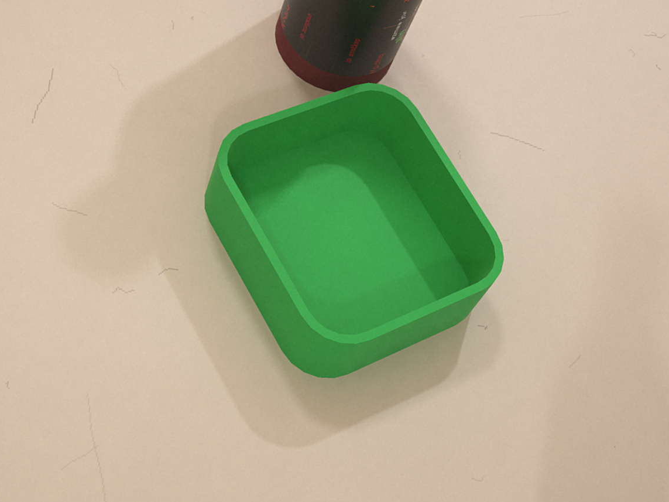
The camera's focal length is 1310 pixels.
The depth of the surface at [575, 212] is 67.8 centimetres.
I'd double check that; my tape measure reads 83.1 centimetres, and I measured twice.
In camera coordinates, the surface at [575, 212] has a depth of 83.1 centimetres.
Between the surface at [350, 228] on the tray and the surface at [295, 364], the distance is 9.6 centimetres.
